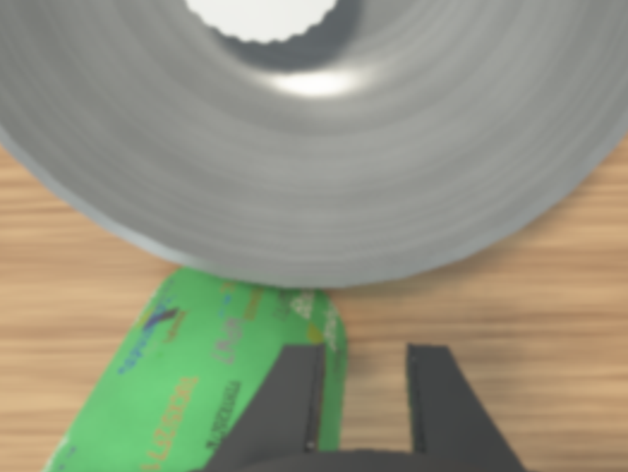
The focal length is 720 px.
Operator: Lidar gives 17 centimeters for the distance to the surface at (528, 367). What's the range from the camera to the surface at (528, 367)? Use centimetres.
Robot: 17
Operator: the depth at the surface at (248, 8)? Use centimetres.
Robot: 11.9
